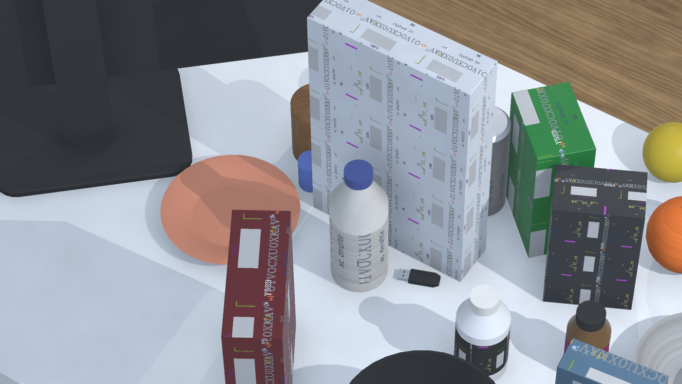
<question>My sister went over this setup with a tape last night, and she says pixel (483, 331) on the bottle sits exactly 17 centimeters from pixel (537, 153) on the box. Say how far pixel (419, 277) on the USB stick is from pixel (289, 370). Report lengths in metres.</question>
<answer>0.19 m</answer>
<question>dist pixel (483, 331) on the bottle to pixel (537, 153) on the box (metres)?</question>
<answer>I get 0.17 m.</answer>
